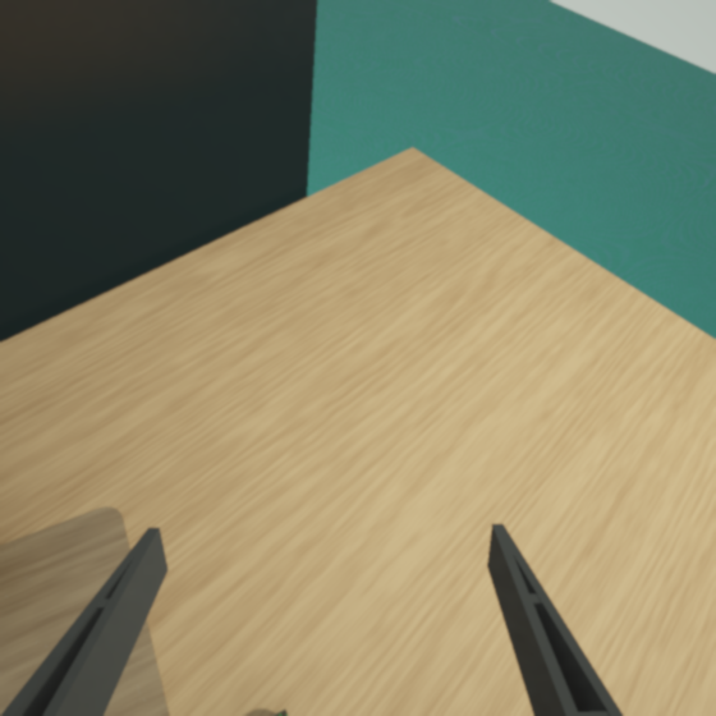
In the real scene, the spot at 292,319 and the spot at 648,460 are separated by 37.1 centimetres, point to point.
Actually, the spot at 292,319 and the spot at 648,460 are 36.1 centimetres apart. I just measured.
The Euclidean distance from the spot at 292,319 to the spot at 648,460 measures 36.1 centimetres.
